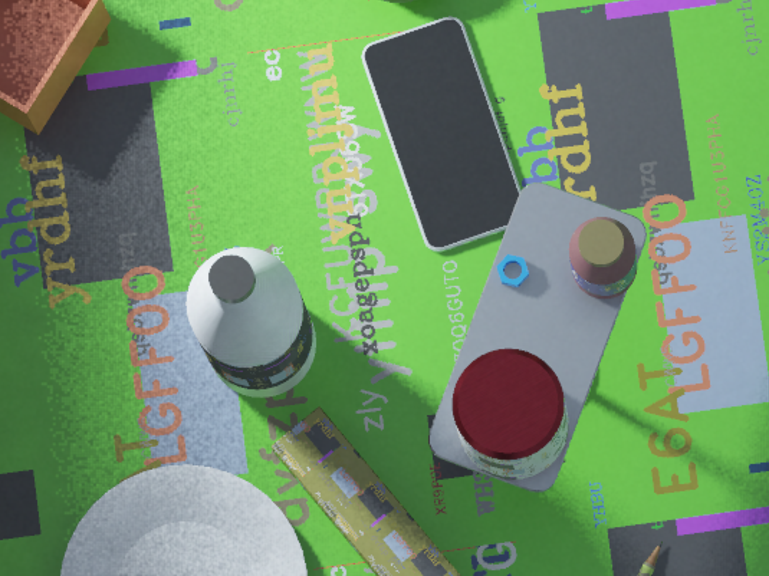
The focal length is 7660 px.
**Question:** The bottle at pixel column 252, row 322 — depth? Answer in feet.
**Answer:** Maybe 16.6 feet.

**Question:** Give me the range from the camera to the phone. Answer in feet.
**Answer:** The phone sits about 17.4 feet away.

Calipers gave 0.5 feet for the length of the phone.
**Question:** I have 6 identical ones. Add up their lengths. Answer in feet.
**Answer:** It works out to 3 feet.

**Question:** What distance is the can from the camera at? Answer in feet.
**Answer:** The camera is 16.4 feet from the can.

